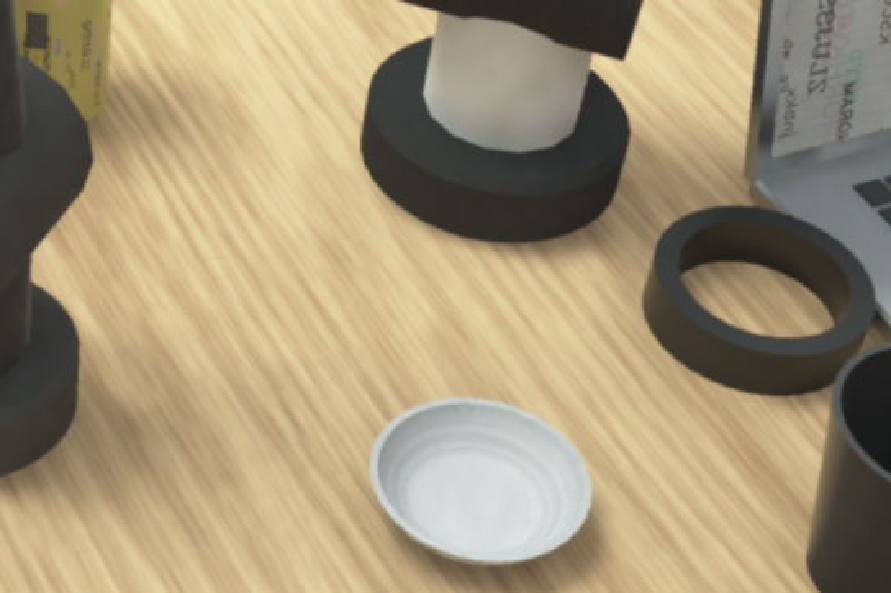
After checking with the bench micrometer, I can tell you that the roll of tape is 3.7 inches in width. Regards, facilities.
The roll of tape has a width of 3.7 inches.
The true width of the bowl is 3.3 inches.
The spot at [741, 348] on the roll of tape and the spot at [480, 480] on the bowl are 5.1 inches apart.
